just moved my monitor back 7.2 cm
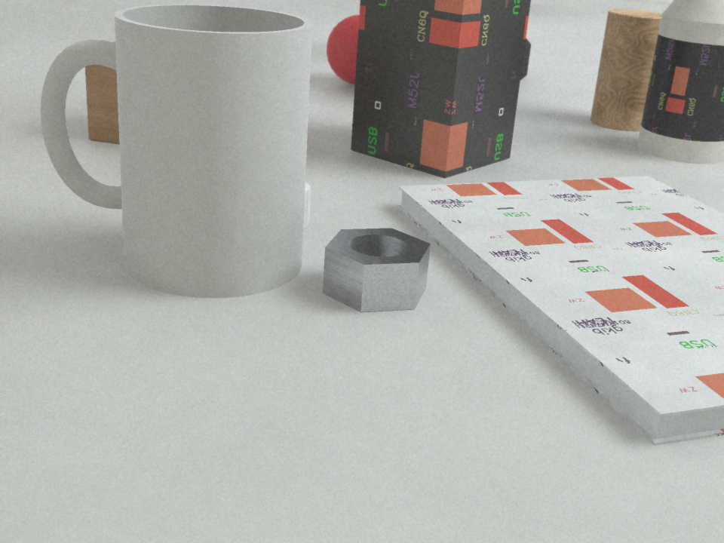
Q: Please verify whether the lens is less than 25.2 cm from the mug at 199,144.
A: Nope
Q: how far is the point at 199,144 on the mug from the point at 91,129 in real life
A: 24.3 cm
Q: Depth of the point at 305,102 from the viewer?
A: 35.8 cm
